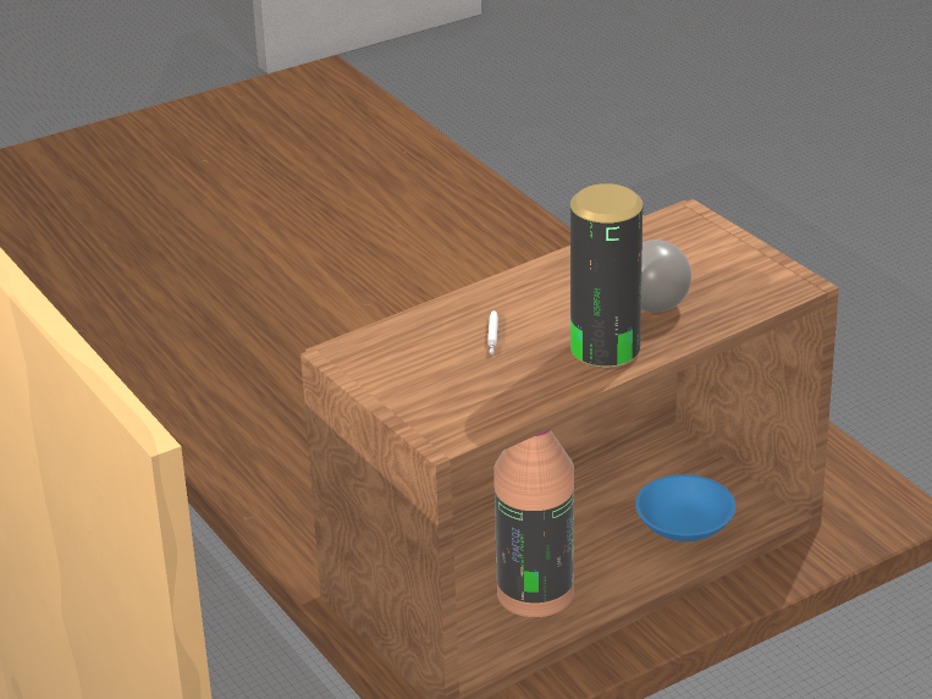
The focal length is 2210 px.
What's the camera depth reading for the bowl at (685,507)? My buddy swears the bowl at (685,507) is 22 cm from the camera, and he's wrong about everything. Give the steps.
Actual size ≈ 8.3 cm
Opposite edges: (637, 507), (734, 507)
Size in the image = 734 − 637 = 97 px
Depth = focal length × actual size / size in the image = 2210 × 8.3 / 97 = 189.1 cm
